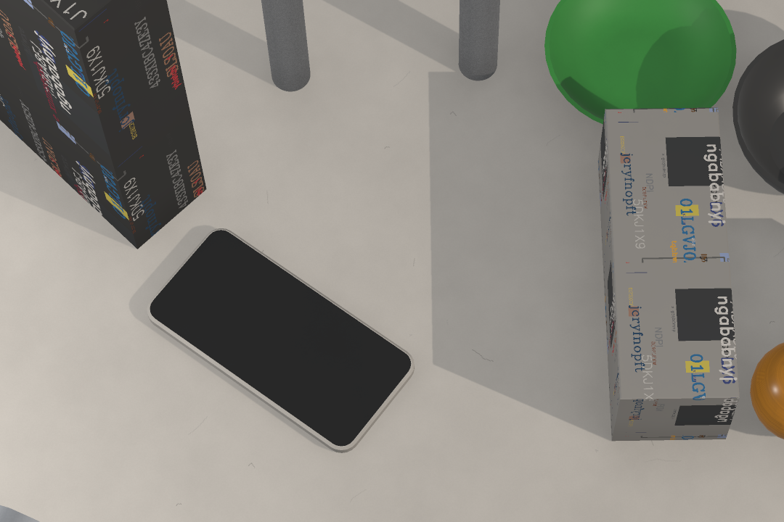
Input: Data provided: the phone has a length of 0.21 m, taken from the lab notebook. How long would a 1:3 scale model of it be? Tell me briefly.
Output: Going by the figure you gave, it's 0.07 m.
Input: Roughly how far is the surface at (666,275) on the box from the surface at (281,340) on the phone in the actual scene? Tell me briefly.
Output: It comes to 0.32 m.
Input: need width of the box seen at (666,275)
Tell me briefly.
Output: 0.1 m
